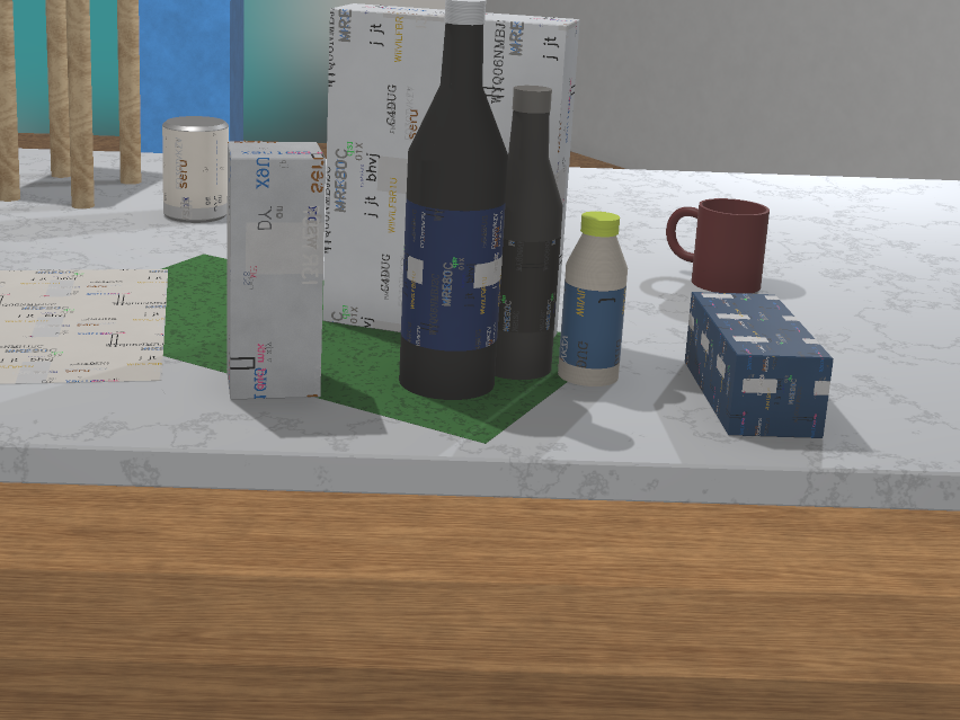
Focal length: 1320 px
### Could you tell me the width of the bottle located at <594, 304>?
0.048 meters

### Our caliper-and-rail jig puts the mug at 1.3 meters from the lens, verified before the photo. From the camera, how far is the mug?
1.3 meters

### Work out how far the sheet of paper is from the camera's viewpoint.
1.138 meters

